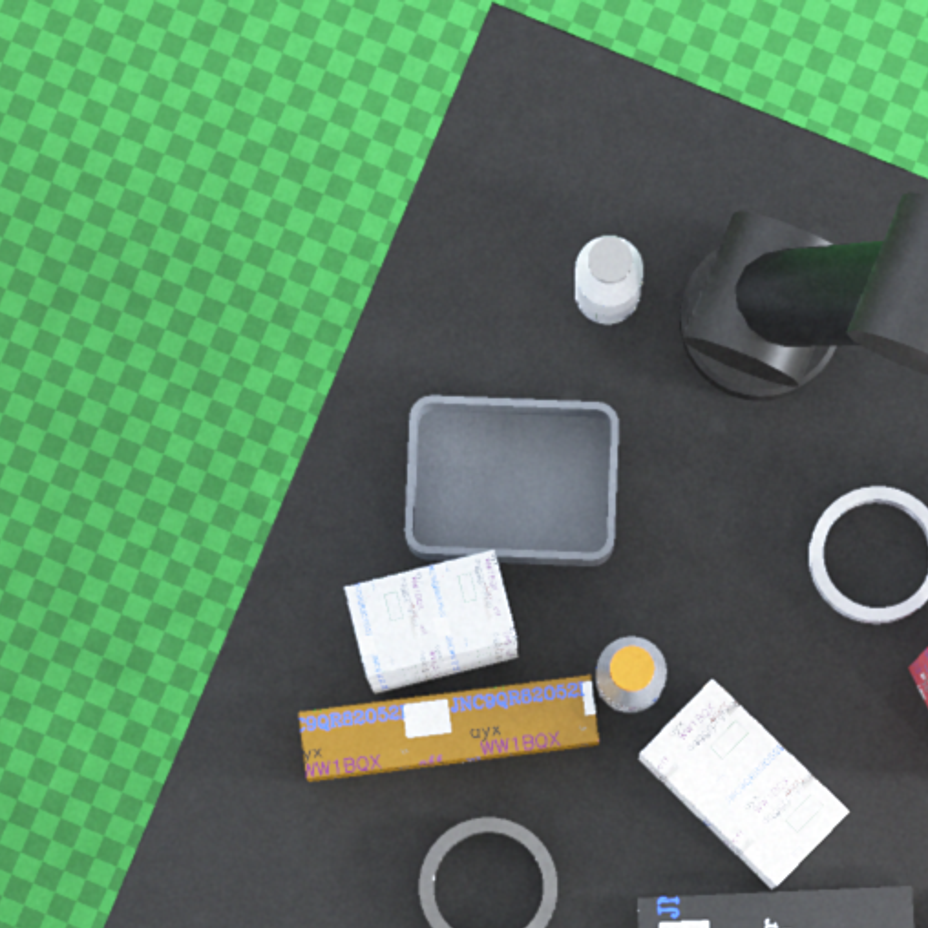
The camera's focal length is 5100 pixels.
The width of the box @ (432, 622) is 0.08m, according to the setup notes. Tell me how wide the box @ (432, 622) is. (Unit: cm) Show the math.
Actual size ≈ 8.0 cm (your figure)
Answer: 8.0 cm
